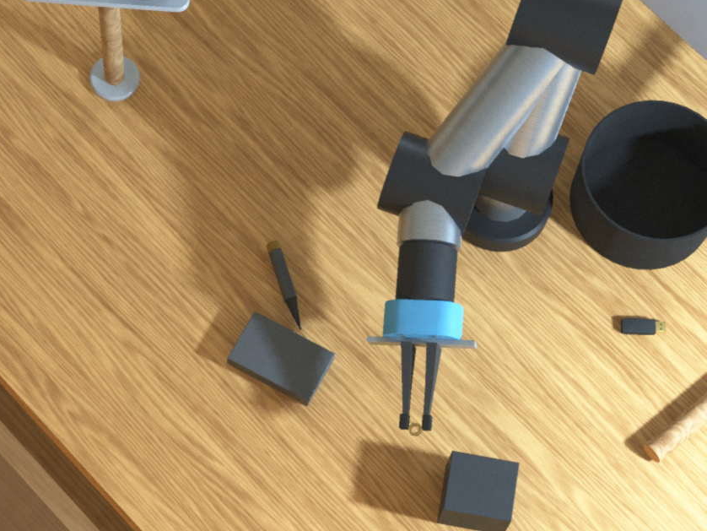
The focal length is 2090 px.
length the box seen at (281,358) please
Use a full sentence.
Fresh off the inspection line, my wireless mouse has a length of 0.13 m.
The true length of the box seen at (281,358), not its pixel size, is 0.1 m.
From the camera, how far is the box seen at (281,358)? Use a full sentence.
The range from the camera to the box seen at (281,358) is 2.31 m.
